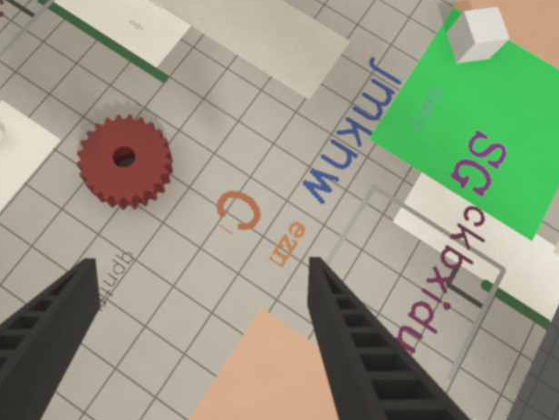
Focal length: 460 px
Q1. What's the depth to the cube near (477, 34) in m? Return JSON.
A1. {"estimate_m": 0.269}

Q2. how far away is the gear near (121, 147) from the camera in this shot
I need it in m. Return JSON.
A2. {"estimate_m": 0.229}

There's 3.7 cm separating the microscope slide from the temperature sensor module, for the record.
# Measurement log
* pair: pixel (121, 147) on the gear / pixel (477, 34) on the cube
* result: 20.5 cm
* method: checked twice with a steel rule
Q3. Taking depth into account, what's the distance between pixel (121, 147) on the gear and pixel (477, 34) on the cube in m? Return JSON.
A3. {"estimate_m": 0.205}

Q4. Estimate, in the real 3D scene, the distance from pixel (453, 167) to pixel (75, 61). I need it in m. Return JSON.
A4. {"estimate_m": 0.221}

